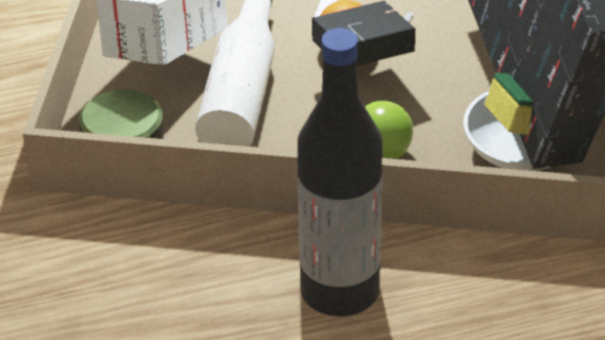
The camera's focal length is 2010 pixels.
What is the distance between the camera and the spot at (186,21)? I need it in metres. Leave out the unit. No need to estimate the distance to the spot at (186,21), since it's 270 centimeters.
2.7
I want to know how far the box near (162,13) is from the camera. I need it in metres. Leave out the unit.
2.65
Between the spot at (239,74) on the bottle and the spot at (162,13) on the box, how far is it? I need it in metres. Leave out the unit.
0.13
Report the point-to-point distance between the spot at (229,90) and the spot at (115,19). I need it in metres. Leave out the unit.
0.18
